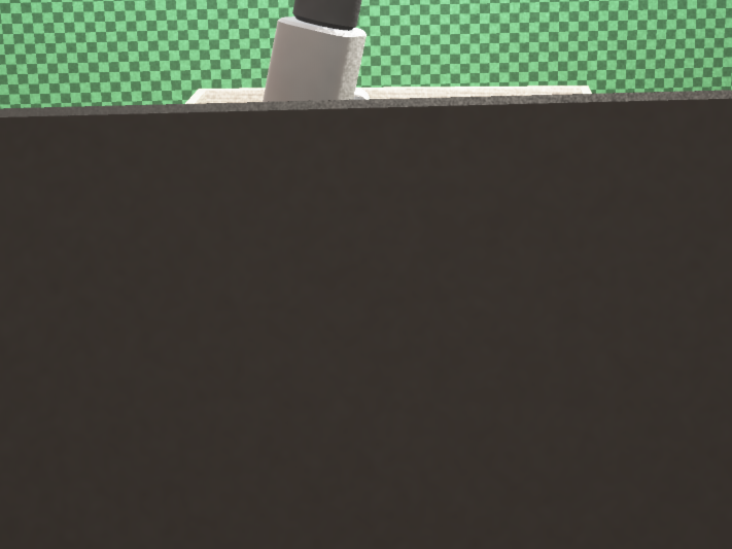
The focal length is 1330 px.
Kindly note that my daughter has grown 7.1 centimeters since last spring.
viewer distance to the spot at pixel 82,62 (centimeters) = 165
